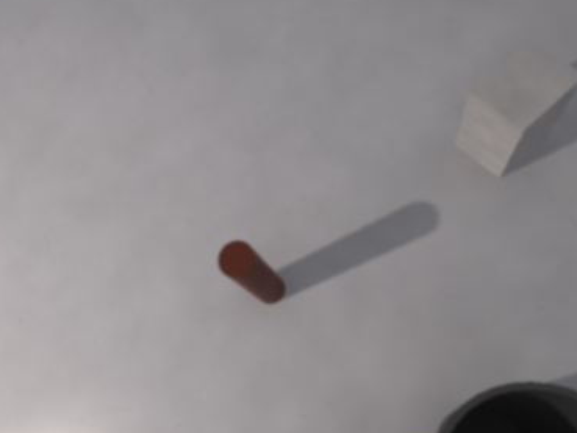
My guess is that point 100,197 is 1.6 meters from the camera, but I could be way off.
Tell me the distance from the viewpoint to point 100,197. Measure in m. 0.386 meters
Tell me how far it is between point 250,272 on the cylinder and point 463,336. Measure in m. 0.144 meters
